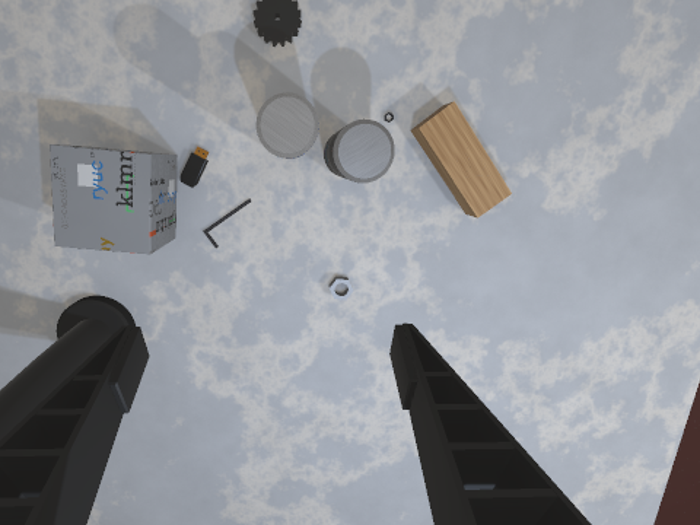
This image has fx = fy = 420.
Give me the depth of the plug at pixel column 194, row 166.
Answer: 45.8 cm.
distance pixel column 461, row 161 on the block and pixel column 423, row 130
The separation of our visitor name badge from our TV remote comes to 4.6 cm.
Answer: 5.4 cm.
